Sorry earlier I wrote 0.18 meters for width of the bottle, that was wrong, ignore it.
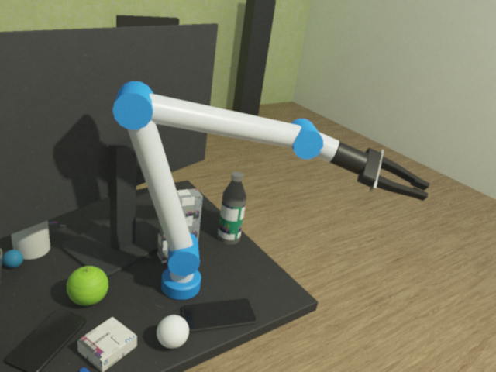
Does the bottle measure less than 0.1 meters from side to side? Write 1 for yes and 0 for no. 1
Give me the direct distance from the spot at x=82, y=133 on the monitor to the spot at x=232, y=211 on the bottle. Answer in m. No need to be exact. 0.41
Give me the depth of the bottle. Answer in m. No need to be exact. 1.1
